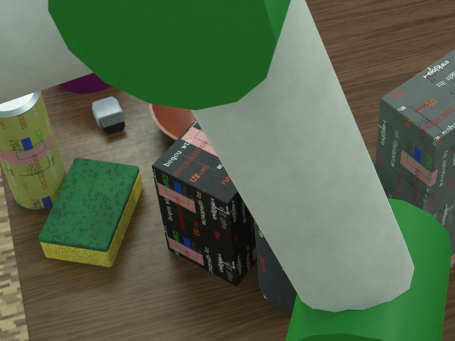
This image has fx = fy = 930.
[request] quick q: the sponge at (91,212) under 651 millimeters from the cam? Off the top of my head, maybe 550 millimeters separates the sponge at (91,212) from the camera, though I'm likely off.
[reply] no
